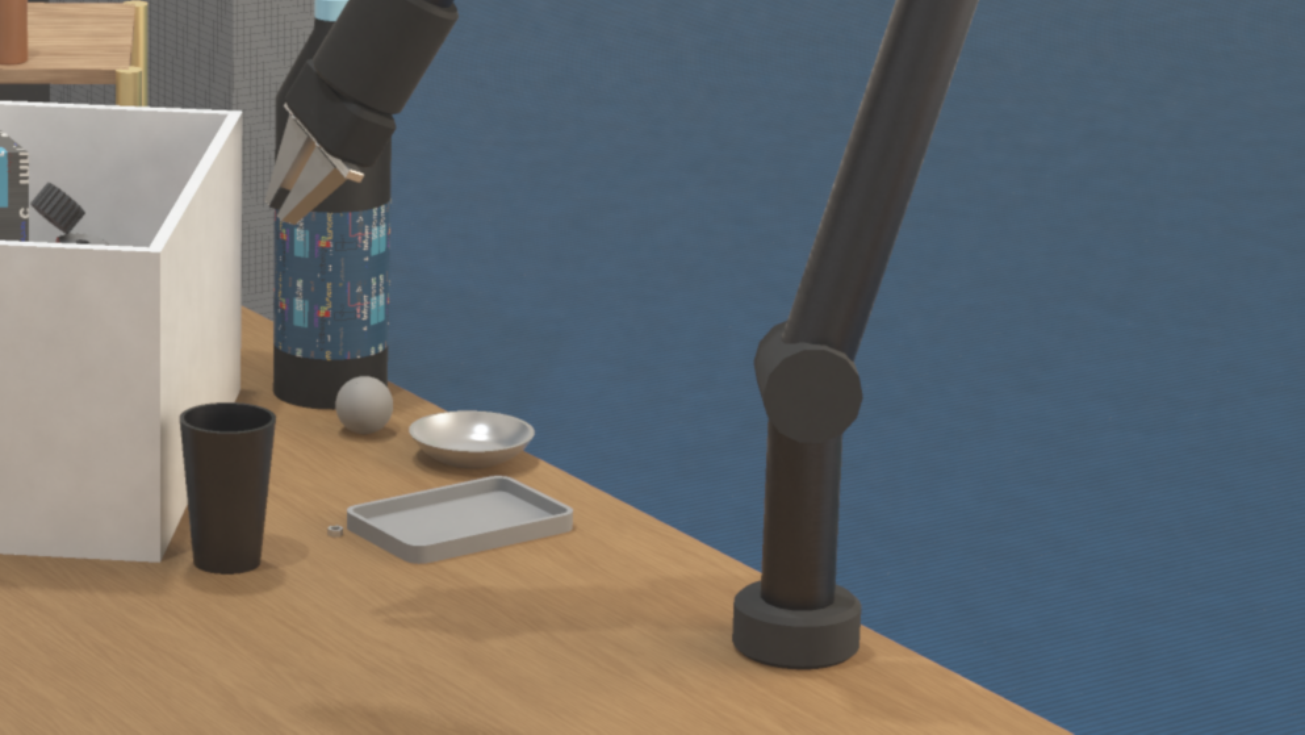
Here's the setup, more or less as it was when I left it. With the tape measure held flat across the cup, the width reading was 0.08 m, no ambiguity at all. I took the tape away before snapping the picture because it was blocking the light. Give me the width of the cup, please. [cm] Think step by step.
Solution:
Physical size: about 8.0 cm (given)
There's nothing to calculate: the width is 8.0 cm.
